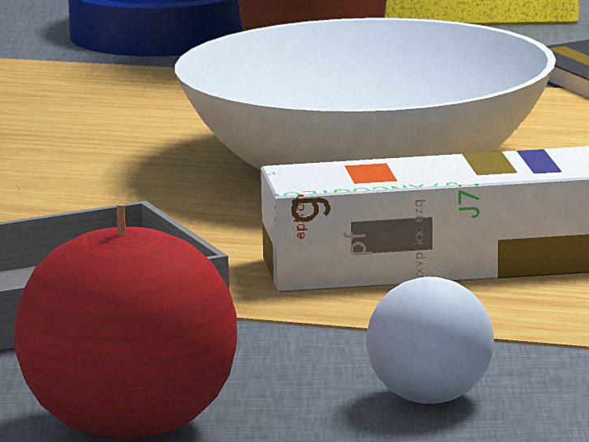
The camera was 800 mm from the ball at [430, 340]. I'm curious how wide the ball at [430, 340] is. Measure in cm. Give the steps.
Distance = 80.0 cm (from the question)
Edge pixels: (369, 325), (490, 355)
Apparent span = √((490 − 369)² + (355 − 325)²) = 125 px
Focal length ≈ 3230 px
Real span = distance × apparent span ÷ focal length = 80.0 × 125 ÷ 3230 = 3.1 cm
